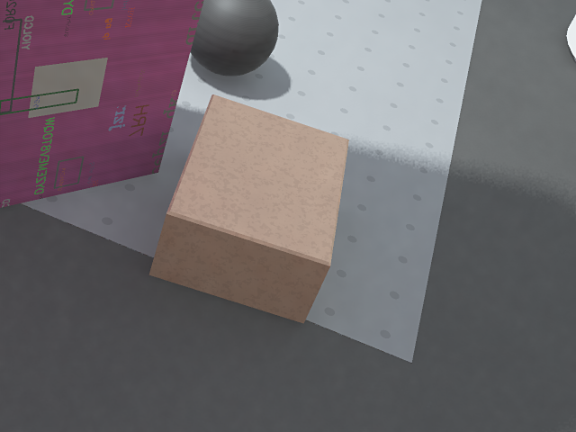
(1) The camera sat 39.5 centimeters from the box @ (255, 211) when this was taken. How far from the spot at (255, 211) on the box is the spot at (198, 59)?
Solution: ~15.7 centimeters
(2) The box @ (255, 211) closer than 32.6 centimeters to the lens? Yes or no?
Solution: No
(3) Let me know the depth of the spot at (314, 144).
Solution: ~44.5 centimeters
